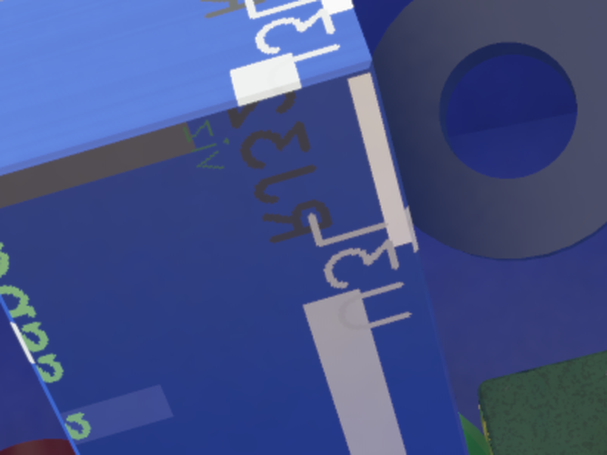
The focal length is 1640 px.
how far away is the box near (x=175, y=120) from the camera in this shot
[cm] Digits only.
24.3
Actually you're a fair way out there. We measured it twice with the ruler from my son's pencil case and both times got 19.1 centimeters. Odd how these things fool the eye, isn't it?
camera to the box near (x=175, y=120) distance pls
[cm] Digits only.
19.1
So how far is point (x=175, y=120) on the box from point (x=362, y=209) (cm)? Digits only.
2.8
